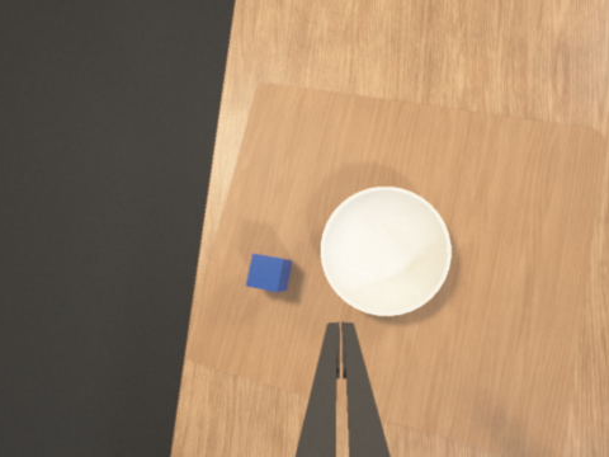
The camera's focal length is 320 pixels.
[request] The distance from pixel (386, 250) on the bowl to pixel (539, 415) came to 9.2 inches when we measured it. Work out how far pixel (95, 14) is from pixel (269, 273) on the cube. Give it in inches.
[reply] 80.8 inches
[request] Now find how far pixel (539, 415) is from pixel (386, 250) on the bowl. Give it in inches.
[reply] 9.2 inches
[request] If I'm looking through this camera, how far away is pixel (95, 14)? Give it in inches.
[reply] 69.2 inches
